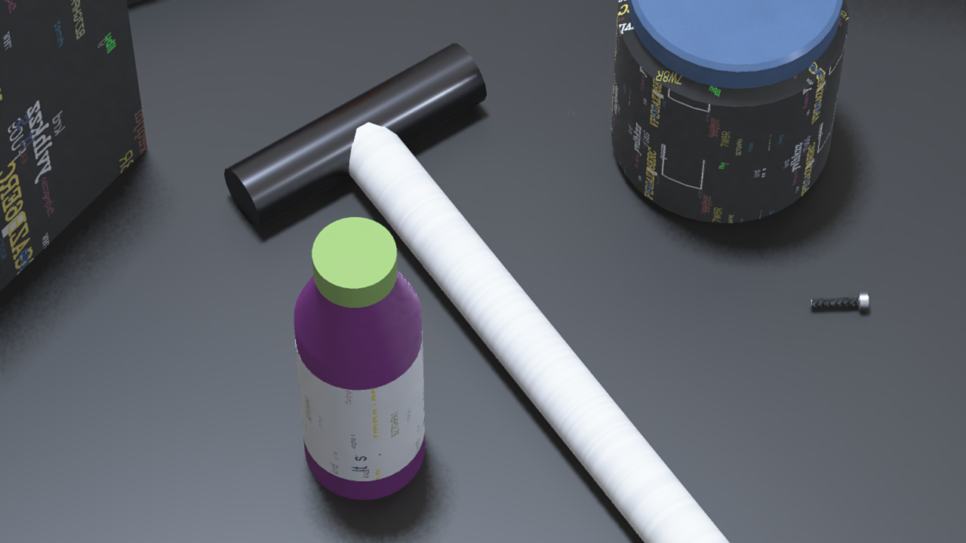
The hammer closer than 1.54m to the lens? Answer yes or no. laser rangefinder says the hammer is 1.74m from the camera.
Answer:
No.
